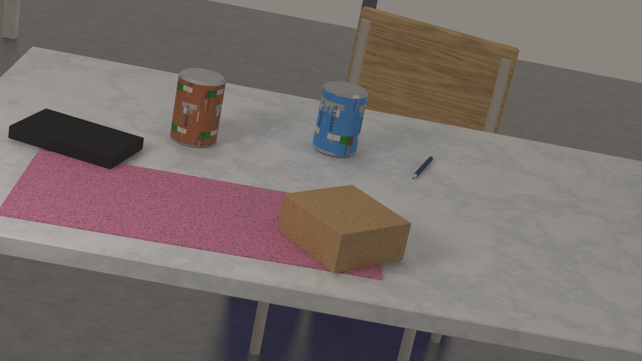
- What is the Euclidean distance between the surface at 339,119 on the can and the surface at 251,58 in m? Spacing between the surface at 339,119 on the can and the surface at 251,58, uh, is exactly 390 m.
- I think there's been a mix-up: it looks like 3.51 m, not 390 m.
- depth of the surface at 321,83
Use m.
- around 5.11 m
